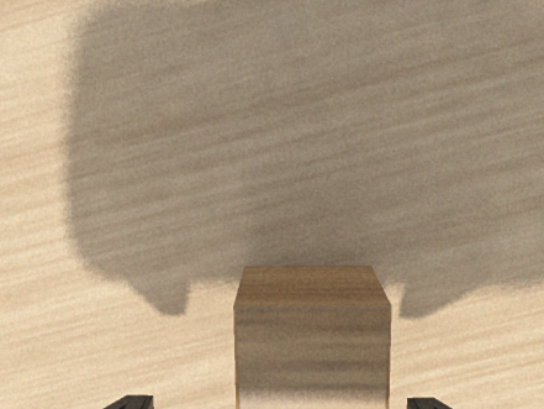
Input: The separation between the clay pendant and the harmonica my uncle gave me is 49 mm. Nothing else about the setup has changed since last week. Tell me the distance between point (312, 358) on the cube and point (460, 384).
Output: 62 mm
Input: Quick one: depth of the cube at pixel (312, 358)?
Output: 134 mm
